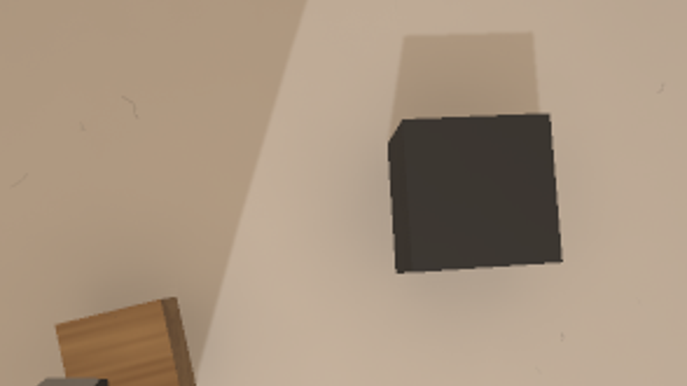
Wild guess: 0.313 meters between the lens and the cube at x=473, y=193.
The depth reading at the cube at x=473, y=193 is 0.227 meters.
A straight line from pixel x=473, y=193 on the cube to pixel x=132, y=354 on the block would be 0.105 meters long.
